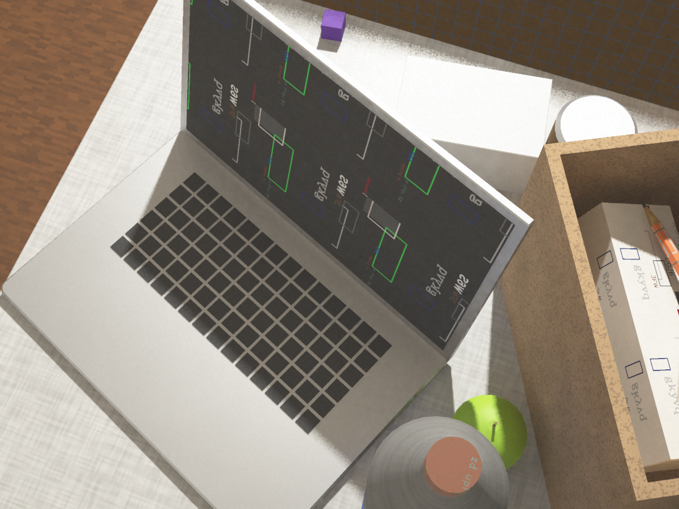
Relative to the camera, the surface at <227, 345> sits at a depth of 0.817 m.
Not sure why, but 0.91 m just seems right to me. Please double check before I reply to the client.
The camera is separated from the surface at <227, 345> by 0.817 m.
